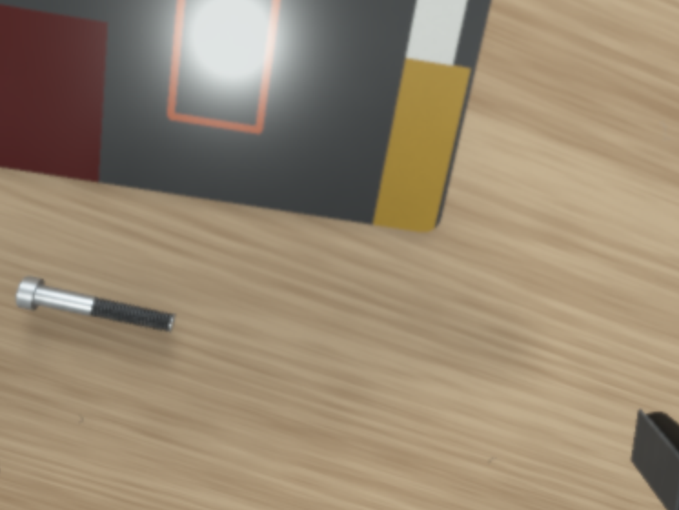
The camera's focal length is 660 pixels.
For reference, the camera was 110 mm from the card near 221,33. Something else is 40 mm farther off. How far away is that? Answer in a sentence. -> Going by the figure you gave, it's 150 mm.
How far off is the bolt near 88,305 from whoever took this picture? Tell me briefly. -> 123 mm.
